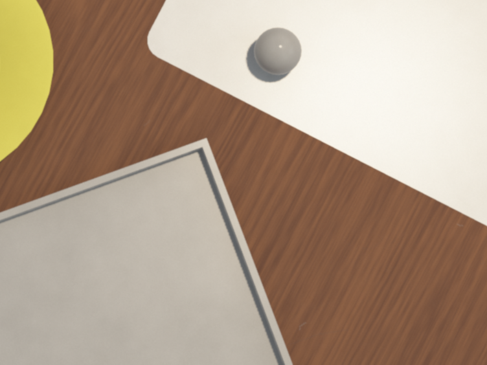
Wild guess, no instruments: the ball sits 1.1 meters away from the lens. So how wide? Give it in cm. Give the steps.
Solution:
Distance from the camera ≈ 136.3 cm
Endpoints: (261, 67), (294, 34)
Span in pixels = √((294 - 261)² + (67 - 34)²) = 47 px
Focal length ≈ 2090 px
True span = distance from the camera · span in pixels / focal length = 136.3 · 47 / 2090 = 3.1 cm
